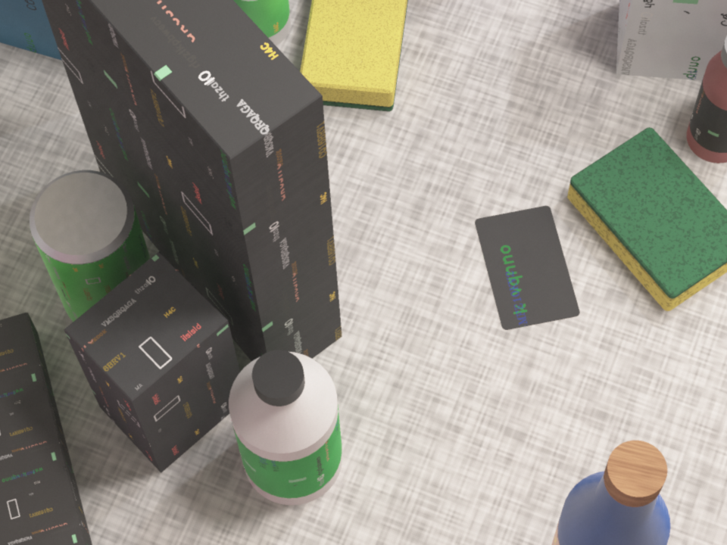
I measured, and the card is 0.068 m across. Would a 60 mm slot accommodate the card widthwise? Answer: No.
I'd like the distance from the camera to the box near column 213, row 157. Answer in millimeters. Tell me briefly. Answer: The camera is separated from the box near column 213, row 157 by 1087 mm.
